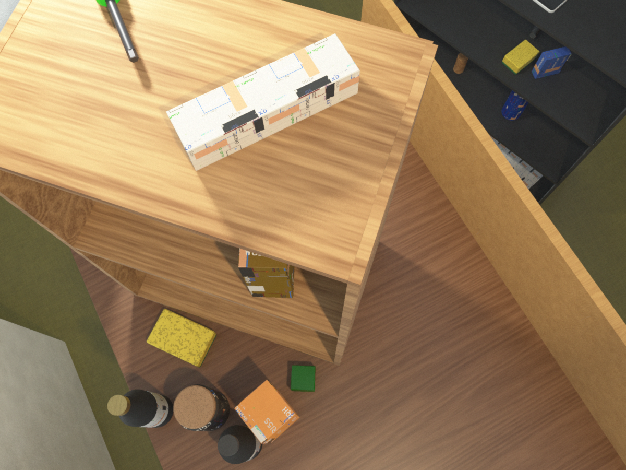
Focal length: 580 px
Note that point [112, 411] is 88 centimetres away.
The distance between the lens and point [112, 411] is 88 centimetres.
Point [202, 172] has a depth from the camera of 55.3 centimetres.
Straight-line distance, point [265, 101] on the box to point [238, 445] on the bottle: 55.7 centimetres.
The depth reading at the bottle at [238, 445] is 87.1 centimetres.
